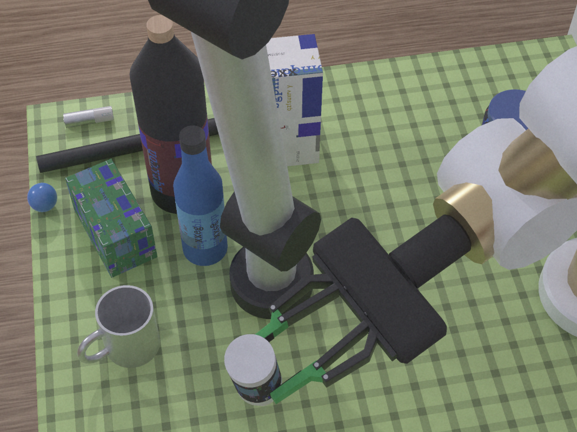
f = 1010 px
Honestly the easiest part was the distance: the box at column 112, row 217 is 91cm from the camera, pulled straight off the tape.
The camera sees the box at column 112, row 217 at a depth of 91cm.
